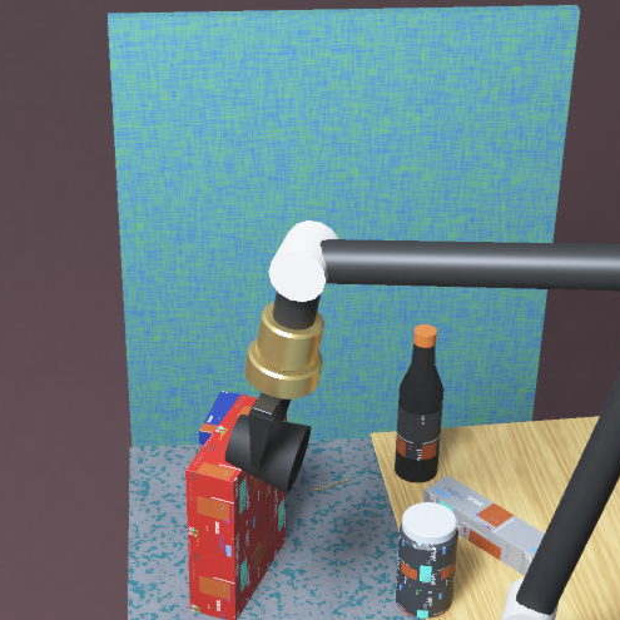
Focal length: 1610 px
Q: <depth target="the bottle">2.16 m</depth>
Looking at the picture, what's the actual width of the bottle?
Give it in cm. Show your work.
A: Distance from the camera ≈ 216.0 cm (as stated)
Opposite edges: (398, 402), (440, 405)
Apparent size = sqrt((440 - 398)^2 + (405 - 402)^2) = 42 px
Physical size = distance from the camera * apparent size / focal length = 216.0 * 42 / 1610 = 5.6 cm
